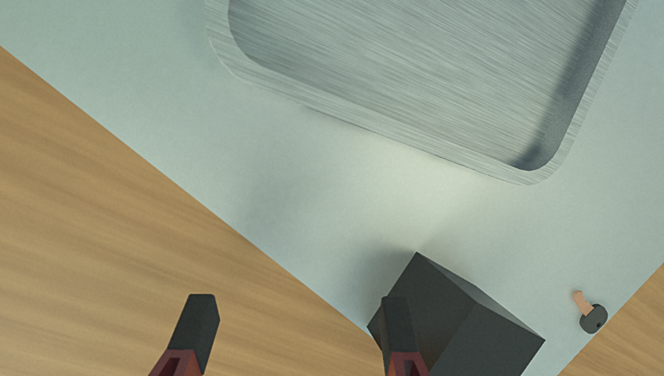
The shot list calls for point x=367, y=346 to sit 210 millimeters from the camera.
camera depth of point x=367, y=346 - 190 millimeters
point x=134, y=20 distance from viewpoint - 123 millimeters
